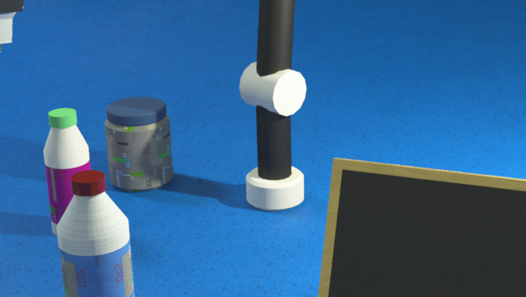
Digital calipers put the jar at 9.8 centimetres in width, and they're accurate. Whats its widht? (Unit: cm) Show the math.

True size = 9.8 cm (given)
No estimate is needed, so the answer is 9.8 cm.
